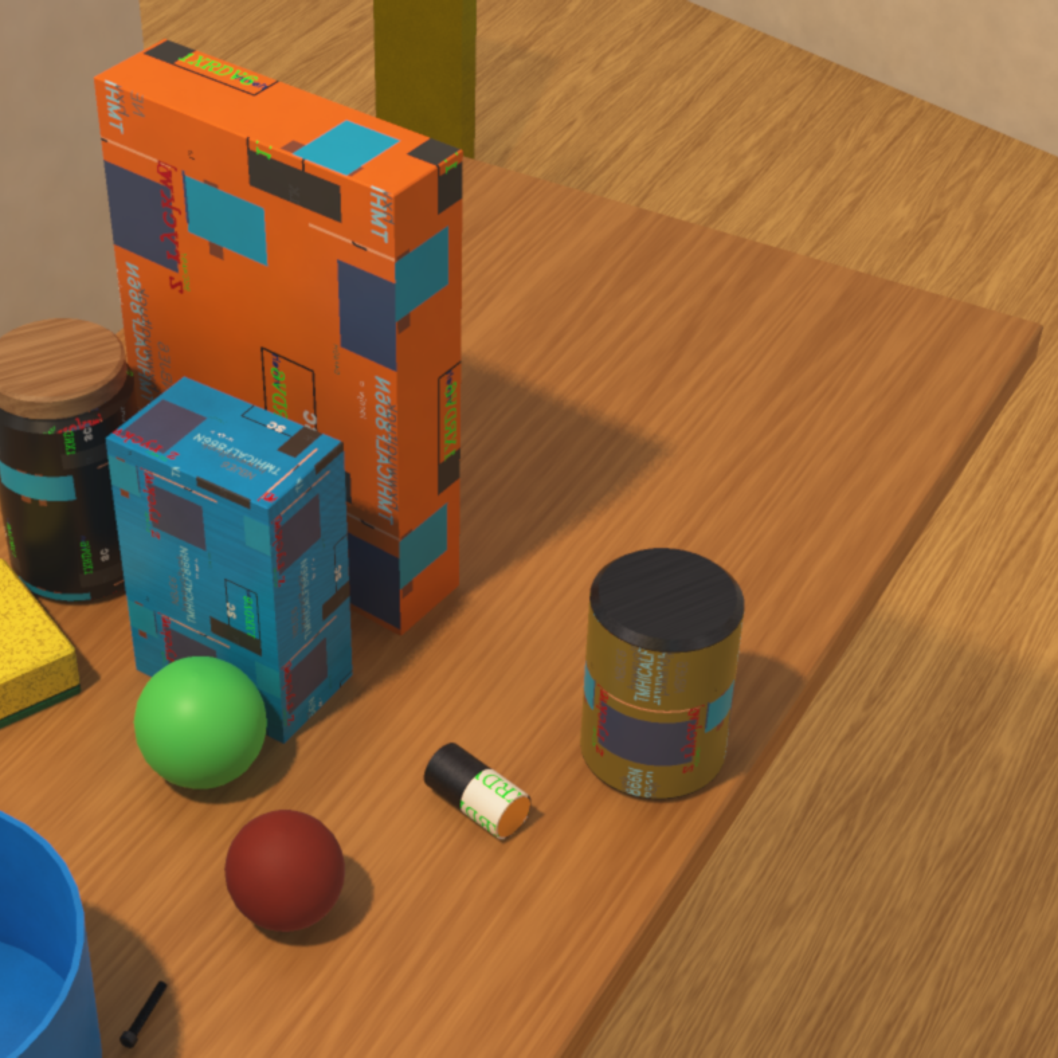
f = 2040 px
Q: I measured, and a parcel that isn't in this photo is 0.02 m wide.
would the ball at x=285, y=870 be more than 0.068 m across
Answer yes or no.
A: No
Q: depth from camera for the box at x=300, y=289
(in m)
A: 1.02 m
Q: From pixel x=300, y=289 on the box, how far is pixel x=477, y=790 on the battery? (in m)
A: 0.264 m
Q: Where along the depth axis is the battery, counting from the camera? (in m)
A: 1 m
